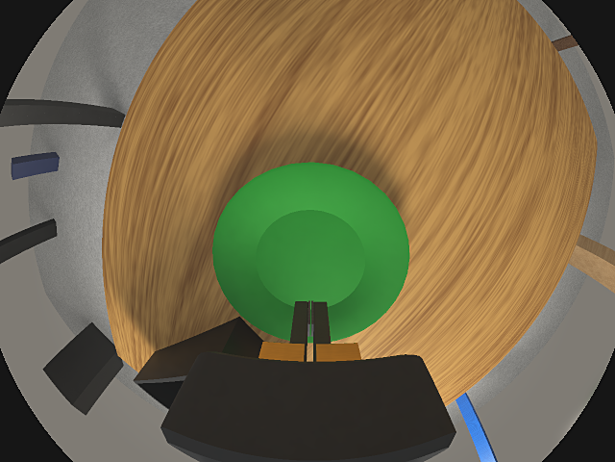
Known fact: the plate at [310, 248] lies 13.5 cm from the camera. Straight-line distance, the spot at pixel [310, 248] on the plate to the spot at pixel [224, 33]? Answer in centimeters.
17.9 cm
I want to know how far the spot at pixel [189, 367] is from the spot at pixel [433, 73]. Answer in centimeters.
28.8 cm
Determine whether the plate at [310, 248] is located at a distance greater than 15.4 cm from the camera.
no
